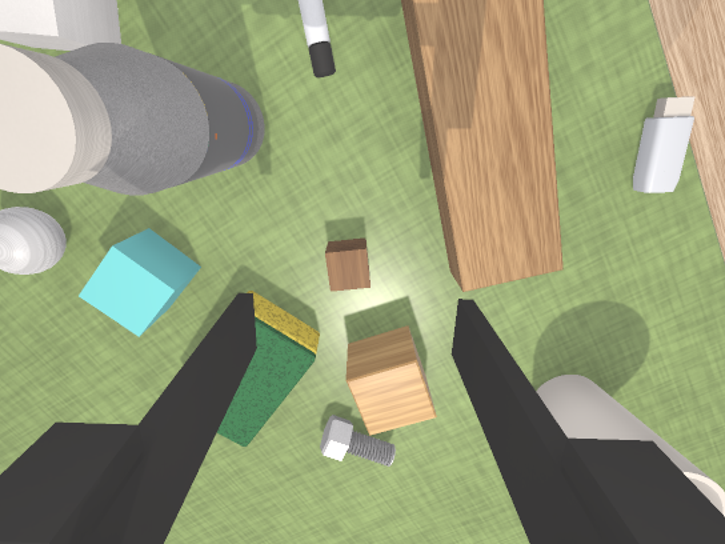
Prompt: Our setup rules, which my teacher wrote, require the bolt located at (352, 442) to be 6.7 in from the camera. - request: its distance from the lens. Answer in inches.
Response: 10.7 in

